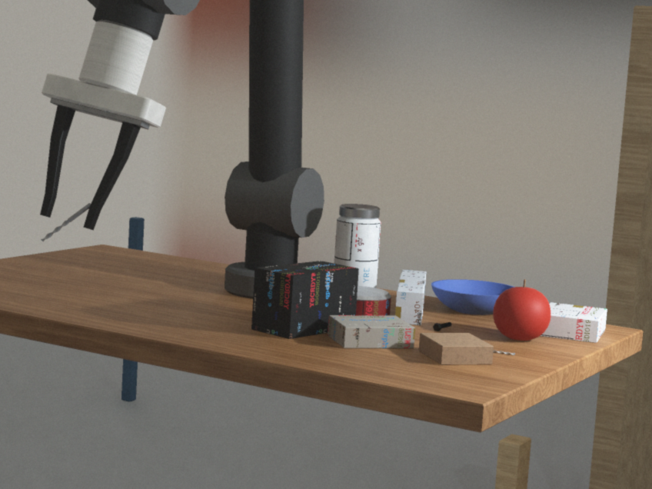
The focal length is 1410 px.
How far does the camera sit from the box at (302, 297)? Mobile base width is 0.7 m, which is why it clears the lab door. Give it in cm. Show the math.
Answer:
Physical size ~ 13.5 cm
Opposite edges: (253, 296), (356, 302)
Apparent size = sqrt((356 - 253)**2 + (302 - 296)**2) = 103 px
Depth = focal length * physical size / apparent size = 1410 * 13.5 / 103 = 184.8 cm
